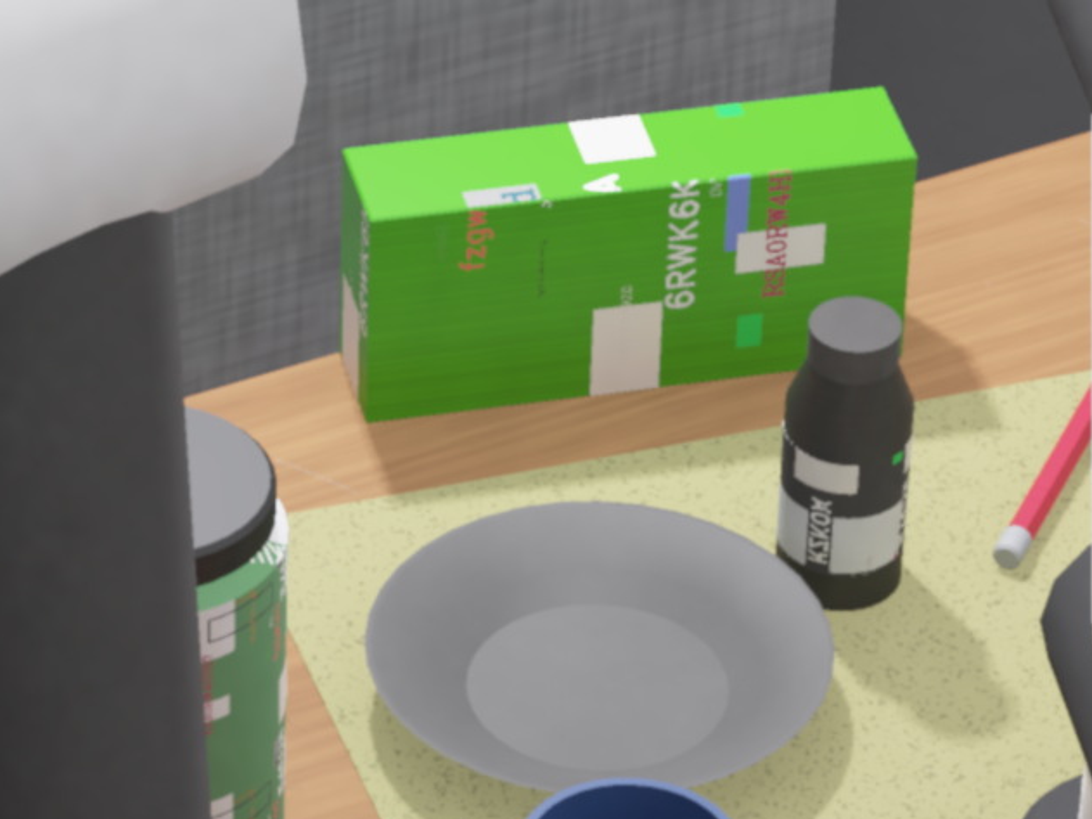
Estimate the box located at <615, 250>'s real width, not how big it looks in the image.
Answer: 0.09 m or so.
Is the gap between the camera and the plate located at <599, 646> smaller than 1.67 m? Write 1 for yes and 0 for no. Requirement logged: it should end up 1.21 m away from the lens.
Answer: 0
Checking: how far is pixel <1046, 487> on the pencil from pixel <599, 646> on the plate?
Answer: ~0.17 m
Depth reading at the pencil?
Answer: 2.47 m.
